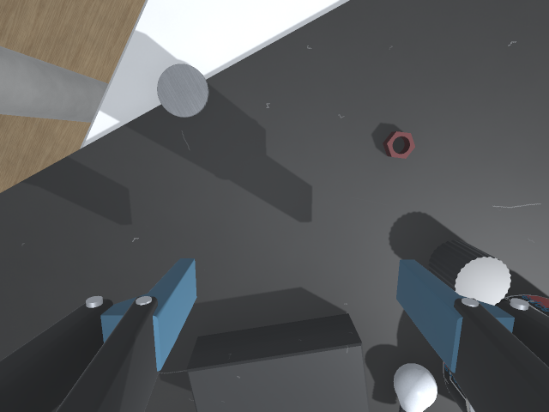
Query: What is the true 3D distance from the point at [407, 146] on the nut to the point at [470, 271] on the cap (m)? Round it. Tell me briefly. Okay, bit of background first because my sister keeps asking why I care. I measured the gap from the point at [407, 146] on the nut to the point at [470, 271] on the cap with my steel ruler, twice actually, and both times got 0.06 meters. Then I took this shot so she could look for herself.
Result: 0.06 meters
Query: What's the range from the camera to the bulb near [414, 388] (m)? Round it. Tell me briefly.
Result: 0.16 meters from the camera.
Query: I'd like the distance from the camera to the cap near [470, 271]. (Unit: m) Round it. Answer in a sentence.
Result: That's 0.14 meters.
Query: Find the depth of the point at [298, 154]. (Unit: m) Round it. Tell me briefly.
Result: 0.15 meters.
